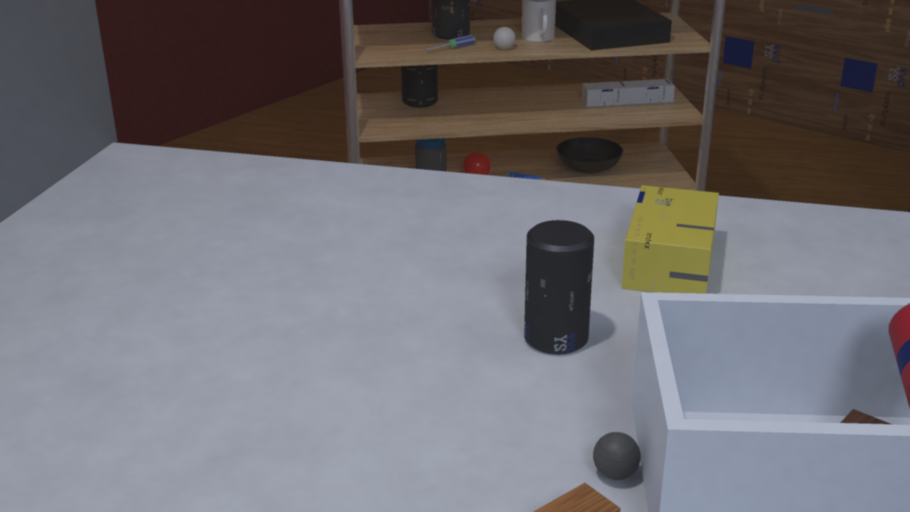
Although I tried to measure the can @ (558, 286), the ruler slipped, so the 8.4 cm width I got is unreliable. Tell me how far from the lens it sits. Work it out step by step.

Real size ~ 6.4 cm
Edge pixels: (525, 286), (591, 288)
Size in pixels = sqrt((591 - 525)**2 + (288 - 286)**2) = 66 px
Focal length ~ 1080 px
Depth = focal length * real size / size in pixels = 1080 * 6.4 / 66 = 104.7 cm
